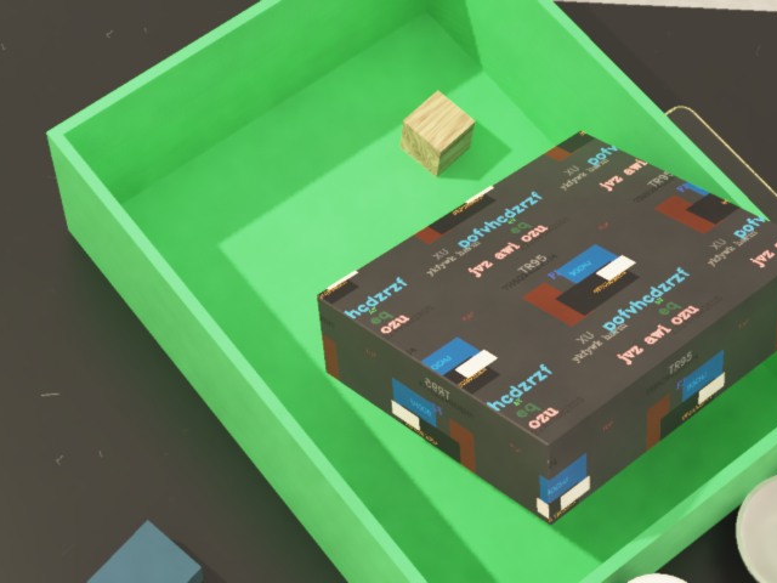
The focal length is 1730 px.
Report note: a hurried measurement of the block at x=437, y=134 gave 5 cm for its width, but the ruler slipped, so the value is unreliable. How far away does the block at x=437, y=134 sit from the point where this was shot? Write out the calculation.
Actual span ≈ 4.5 cm
Edges: (413, 157), (461, 109)
Span in pixels = sqrt((461 - 413)^2 + (157 - 109)^2) = 68 px
Distance = focal length * actual span / span in pixels = 1730 * 4.5 / 68 = 114.5 cm
